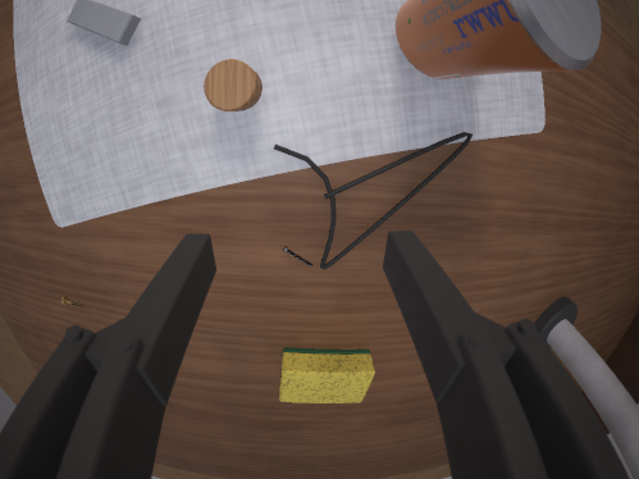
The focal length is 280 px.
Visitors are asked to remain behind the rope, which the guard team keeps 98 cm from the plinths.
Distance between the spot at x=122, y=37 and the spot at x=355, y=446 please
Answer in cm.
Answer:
roughly 60.7 cm
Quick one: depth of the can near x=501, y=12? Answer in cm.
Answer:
That's 6.2 cm.
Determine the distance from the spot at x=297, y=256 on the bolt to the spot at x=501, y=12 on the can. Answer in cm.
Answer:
About 20.1 cm, straight-line.
